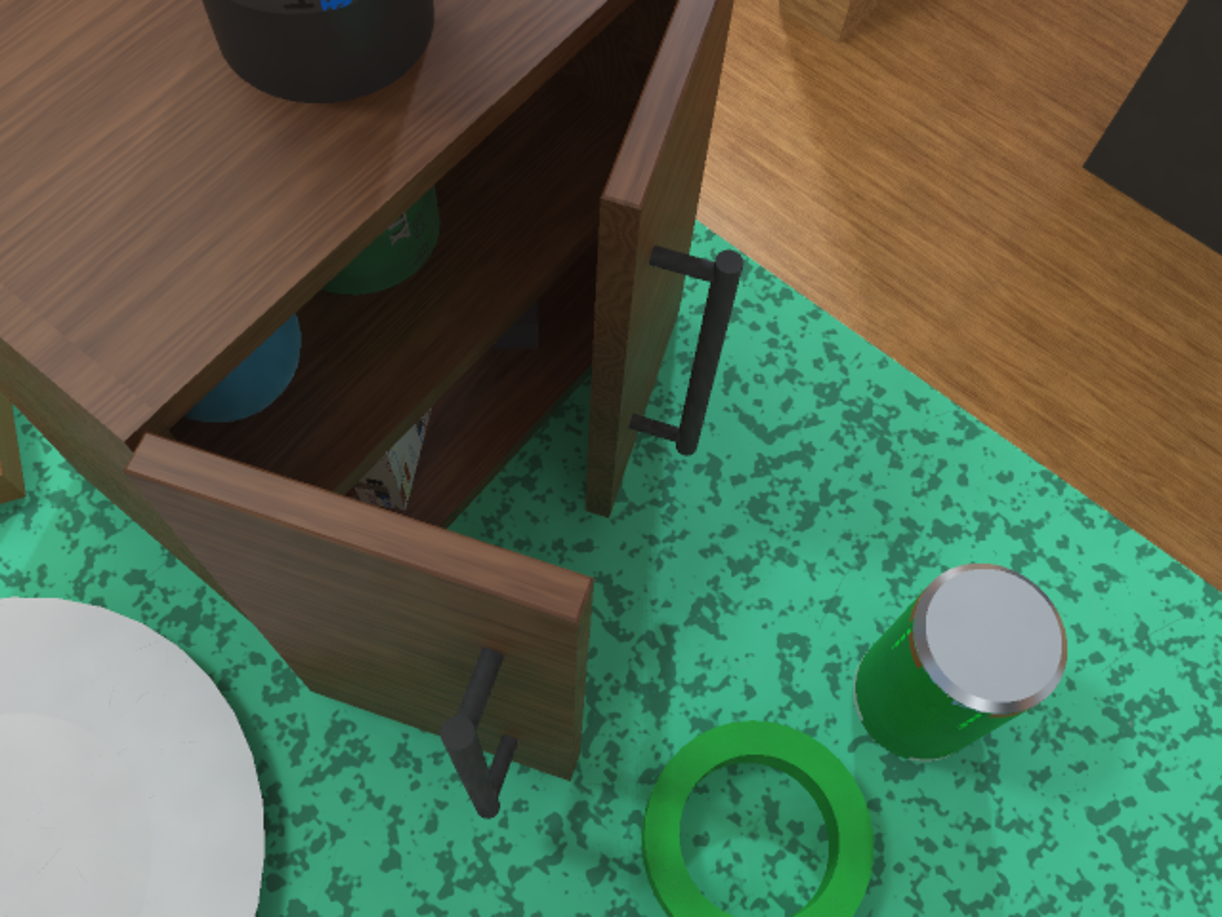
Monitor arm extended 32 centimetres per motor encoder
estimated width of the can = 6.1 centimetres.
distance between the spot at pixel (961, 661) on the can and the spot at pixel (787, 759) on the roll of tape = 11.6 centimetres.
